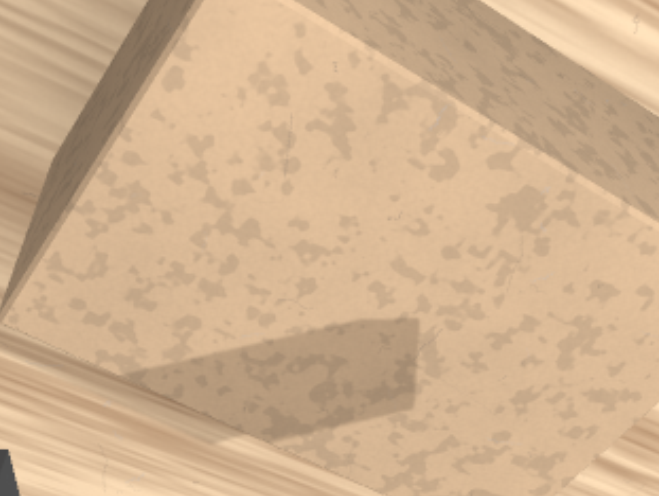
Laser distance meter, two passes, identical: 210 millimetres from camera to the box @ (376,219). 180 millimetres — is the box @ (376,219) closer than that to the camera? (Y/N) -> N.
